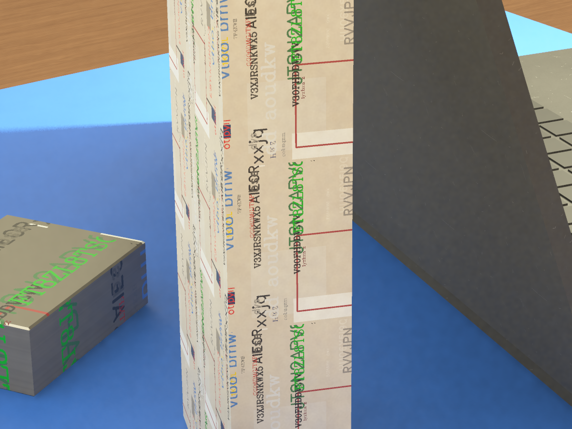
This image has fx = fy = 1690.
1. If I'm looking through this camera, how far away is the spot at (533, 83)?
0.911 m
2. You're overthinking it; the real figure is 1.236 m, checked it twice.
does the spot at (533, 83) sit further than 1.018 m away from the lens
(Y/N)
Y
